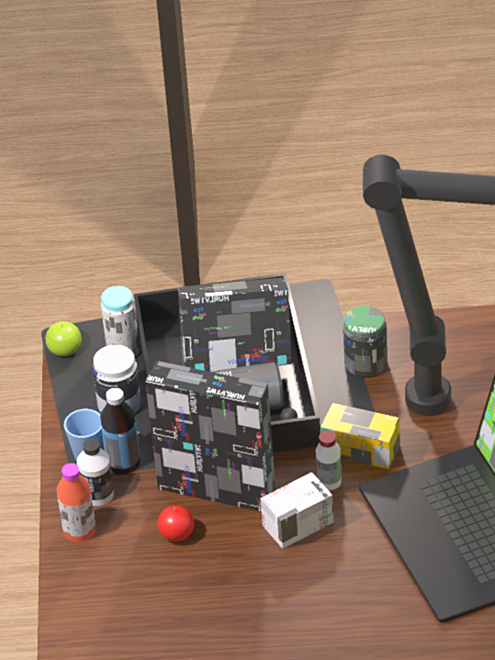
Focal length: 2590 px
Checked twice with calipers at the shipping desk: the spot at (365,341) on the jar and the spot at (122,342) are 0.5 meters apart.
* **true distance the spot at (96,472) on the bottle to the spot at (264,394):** 0.4 meters
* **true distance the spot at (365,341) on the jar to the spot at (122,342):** 0.5 meters
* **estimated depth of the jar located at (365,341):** 5.2 meters
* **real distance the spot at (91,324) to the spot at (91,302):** 1.2 meters
